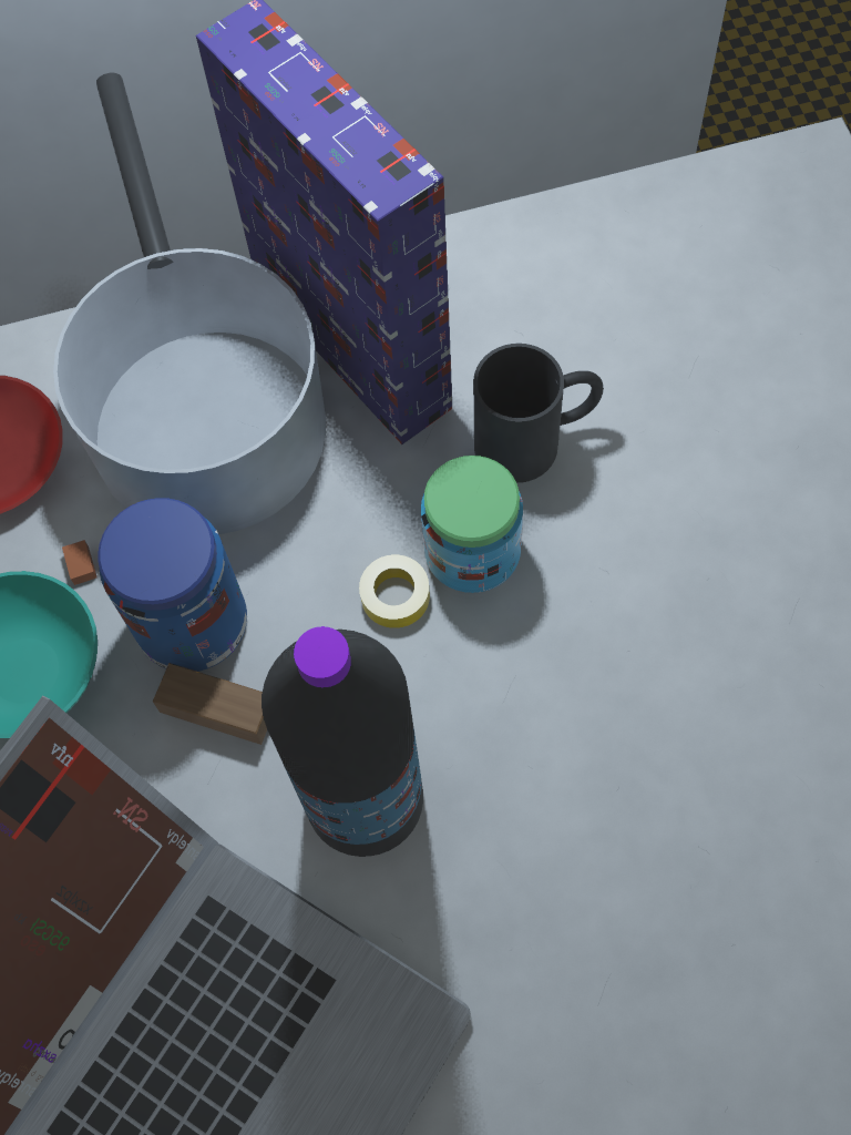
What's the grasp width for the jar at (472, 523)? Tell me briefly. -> Around 7.3 centimeters across.
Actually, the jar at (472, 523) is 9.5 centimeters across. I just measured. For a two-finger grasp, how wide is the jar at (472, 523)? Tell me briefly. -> Using the given value, 9.5 centimeters.
